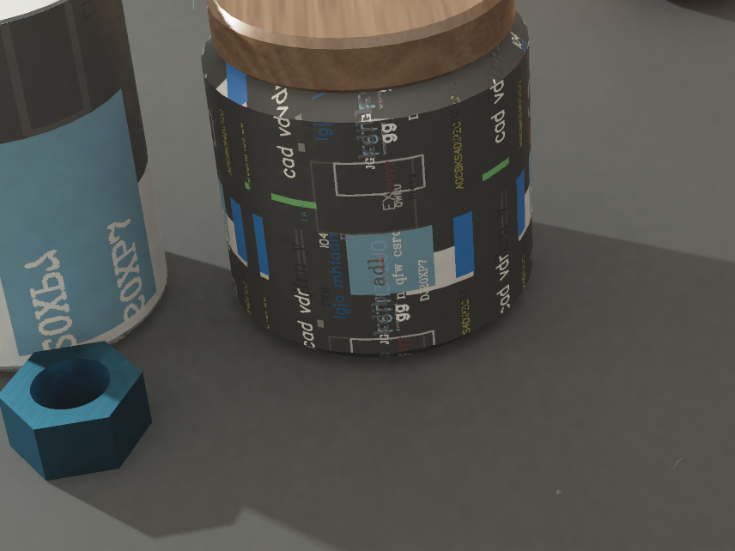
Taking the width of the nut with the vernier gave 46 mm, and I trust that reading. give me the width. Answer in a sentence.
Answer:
I'll go with the given 46 mm.
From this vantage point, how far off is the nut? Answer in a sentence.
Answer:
The depth is 487 mm.
